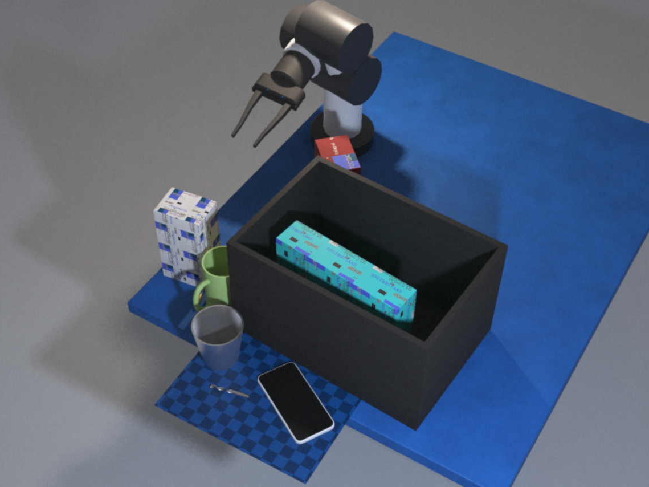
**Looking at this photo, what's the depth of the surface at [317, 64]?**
6.3 ft.

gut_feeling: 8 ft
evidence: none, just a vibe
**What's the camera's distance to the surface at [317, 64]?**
6.3 ft.

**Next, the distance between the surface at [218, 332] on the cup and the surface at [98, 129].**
5.1 ft.

